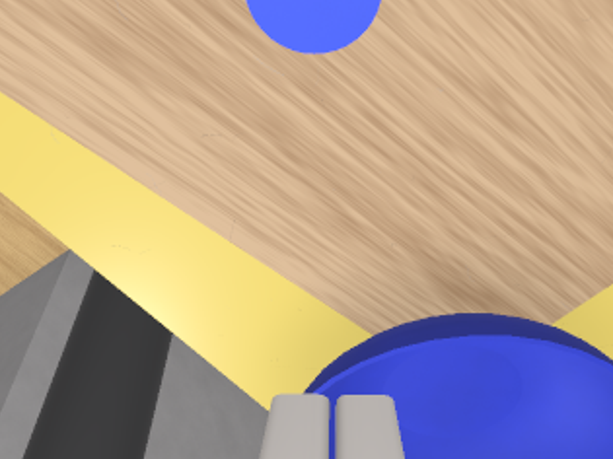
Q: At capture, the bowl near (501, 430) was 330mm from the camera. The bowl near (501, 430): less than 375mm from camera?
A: yes
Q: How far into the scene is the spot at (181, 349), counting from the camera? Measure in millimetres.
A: 1205mm
